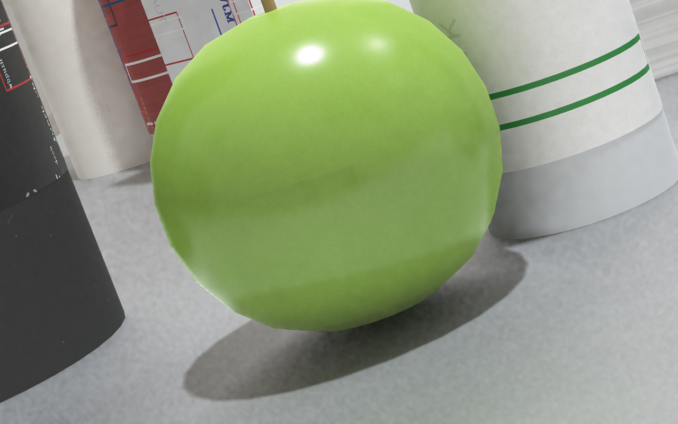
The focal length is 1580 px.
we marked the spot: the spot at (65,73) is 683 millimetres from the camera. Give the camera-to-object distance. 683 millimetres
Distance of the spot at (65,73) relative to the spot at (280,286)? 414 millimetres
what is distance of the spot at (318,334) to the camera 319 millimetres
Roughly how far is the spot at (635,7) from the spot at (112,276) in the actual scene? 169 millimetres
